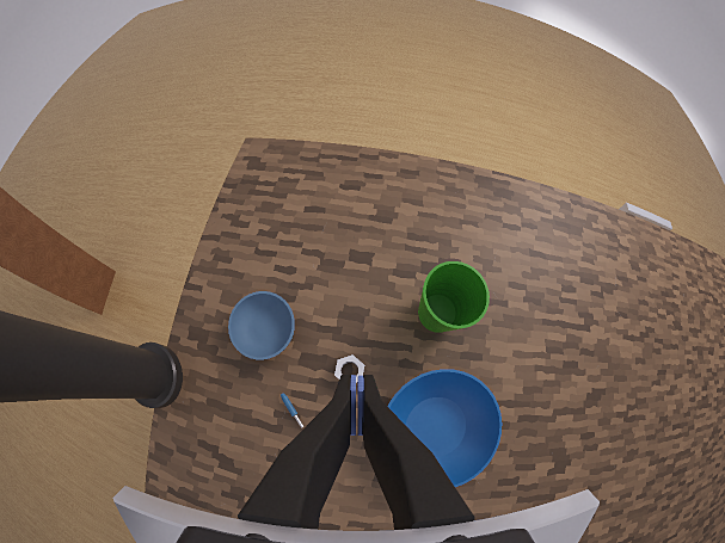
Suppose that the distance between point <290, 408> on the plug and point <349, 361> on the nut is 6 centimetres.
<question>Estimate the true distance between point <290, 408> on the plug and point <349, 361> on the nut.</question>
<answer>6 centimetres.</answer>
